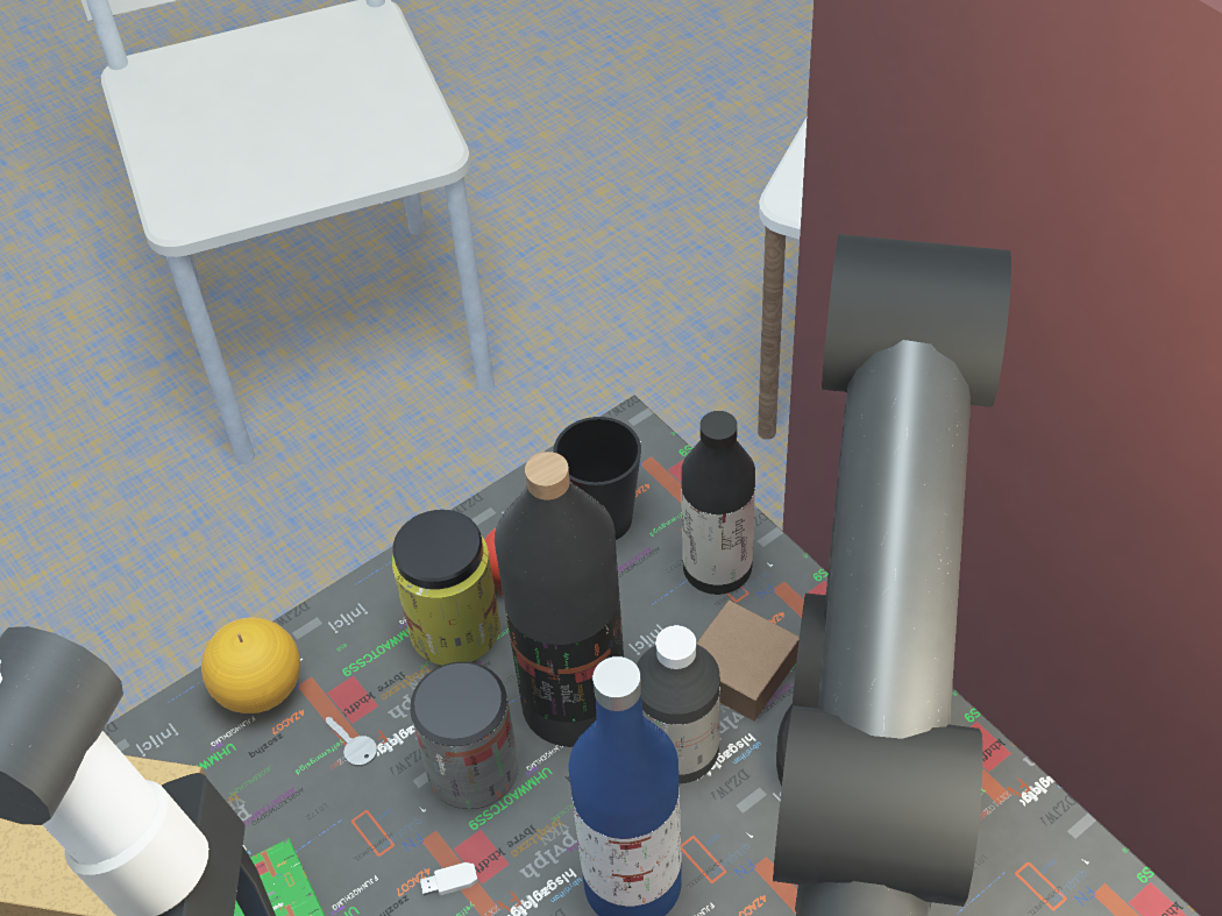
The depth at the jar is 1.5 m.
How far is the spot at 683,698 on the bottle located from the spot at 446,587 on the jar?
about 0.24 m

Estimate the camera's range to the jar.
1.5 m

